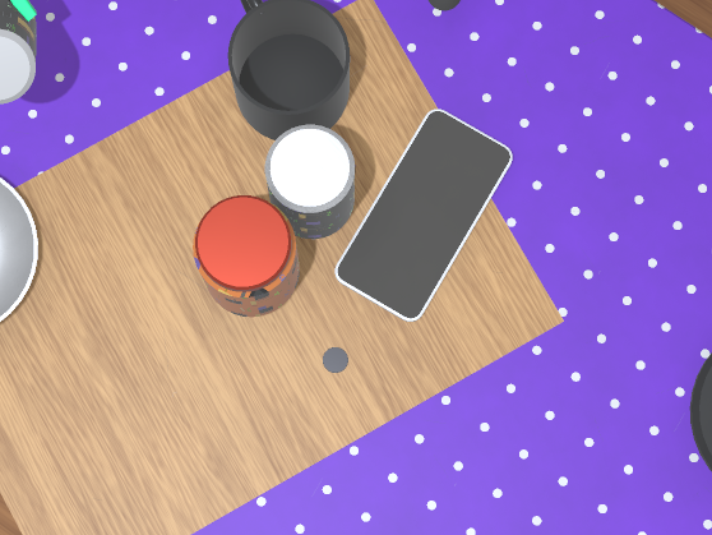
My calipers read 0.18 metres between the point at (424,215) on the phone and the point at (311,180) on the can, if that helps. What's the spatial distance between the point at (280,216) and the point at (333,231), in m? 0.16
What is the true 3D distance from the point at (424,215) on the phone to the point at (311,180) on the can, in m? 0.18
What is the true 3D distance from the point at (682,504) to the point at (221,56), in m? 0.63
